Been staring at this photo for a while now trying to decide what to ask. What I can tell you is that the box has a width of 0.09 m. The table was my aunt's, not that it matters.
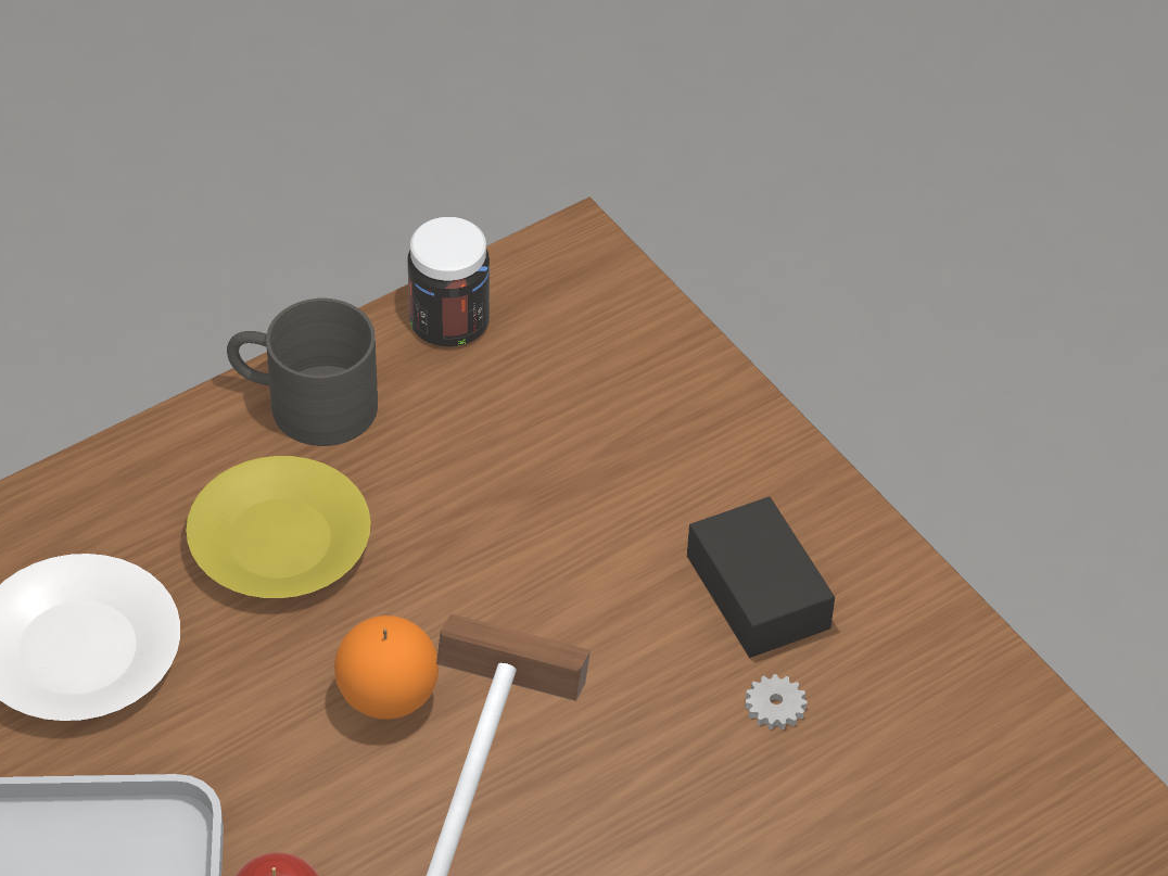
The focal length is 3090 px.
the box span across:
0.09 m
